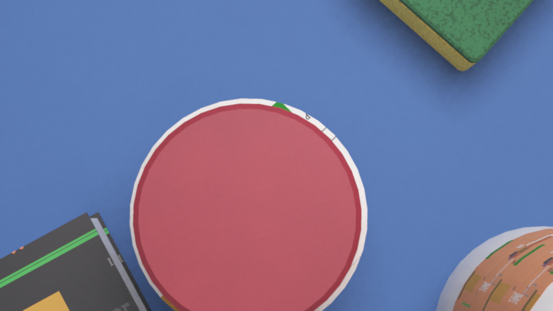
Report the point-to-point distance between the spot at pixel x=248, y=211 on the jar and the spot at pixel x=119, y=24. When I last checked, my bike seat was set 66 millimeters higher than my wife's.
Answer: 140 millimeters
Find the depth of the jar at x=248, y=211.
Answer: 380 millimeters
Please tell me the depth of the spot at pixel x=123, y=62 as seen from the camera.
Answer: 485 millimeters
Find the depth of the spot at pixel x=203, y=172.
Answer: 381 millimeters
